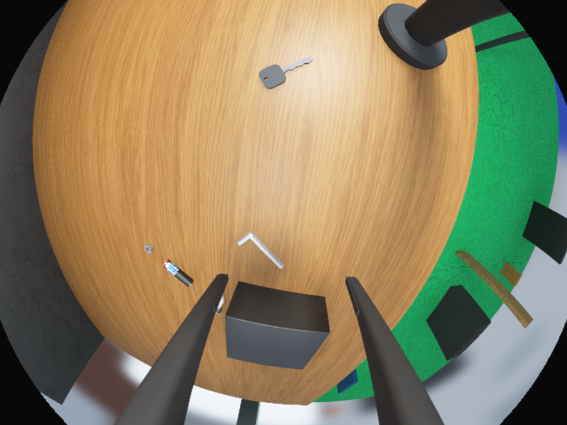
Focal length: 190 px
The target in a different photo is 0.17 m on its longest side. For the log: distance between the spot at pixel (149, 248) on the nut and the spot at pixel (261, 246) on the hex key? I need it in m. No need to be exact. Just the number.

0.18

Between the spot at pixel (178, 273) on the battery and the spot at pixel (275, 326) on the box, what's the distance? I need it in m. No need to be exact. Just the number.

0.16

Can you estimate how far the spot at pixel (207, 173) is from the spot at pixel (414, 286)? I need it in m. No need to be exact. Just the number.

0.33

